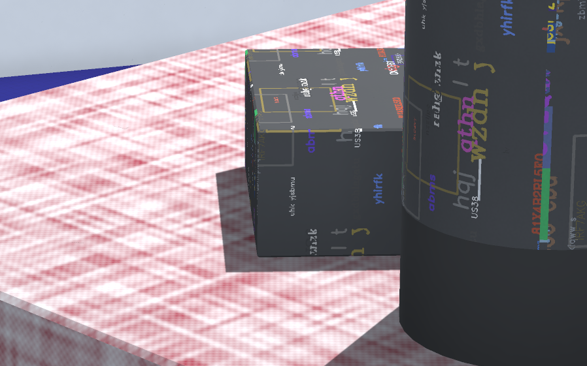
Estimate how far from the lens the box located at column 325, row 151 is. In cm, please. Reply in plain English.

The box located at column 325, row 151 is at a depth of 91.4cm.

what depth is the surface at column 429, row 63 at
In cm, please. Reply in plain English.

The distance between the lens and the surface at column 429, row 63 is 82.3cm.

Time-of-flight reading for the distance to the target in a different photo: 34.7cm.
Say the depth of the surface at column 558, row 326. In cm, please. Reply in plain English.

The surface at column 558, row 326 has a depth from the camera of 82.8cm.

